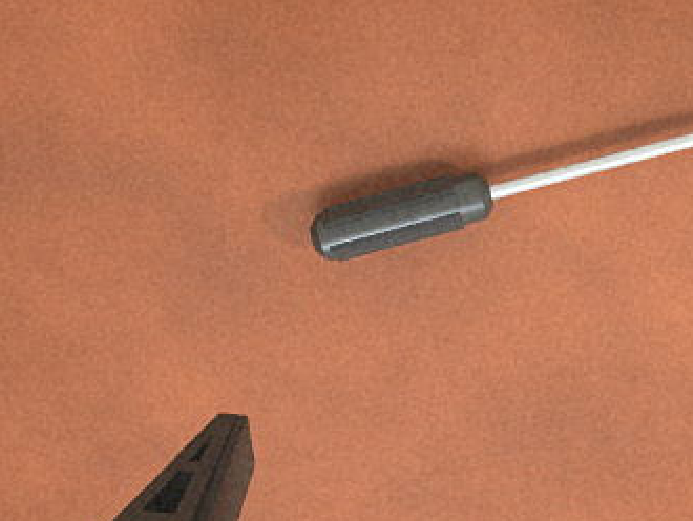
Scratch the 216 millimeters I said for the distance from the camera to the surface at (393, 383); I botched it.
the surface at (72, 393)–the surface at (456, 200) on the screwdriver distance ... 158 millimeters
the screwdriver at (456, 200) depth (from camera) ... 188 millimeters
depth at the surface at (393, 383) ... 228 millimeters
